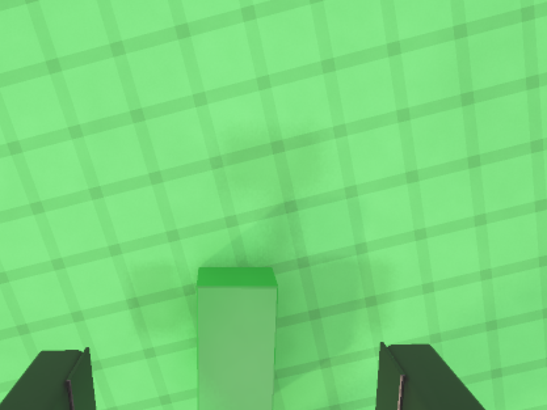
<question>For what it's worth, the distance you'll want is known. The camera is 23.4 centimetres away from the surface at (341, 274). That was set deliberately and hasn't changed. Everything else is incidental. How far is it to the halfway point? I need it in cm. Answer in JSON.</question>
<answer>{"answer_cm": 11.7}</answer>
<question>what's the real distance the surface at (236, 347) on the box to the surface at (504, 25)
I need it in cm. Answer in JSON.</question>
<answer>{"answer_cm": 19.5}</answer>
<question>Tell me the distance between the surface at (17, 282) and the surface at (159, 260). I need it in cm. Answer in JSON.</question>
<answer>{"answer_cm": 7.6}</answer>
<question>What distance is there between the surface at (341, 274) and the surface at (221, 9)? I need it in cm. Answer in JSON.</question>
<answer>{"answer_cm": 14.3}</answer>
